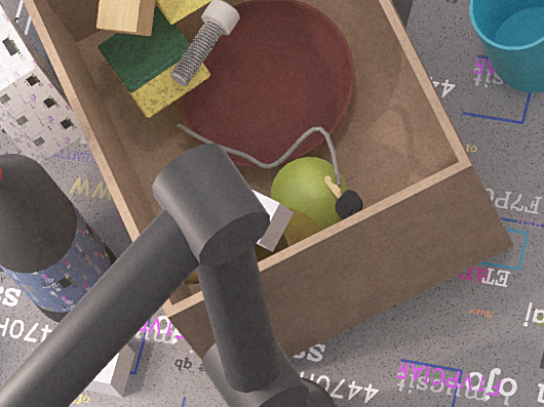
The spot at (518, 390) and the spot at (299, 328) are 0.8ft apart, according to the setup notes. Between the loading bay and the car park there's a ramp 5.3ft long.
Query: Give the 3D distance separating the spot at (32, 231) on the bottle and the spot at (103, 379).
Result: Approximately 0.8ft.
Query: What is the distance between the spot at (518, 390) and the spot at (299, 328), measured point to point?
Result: 0.8ft.
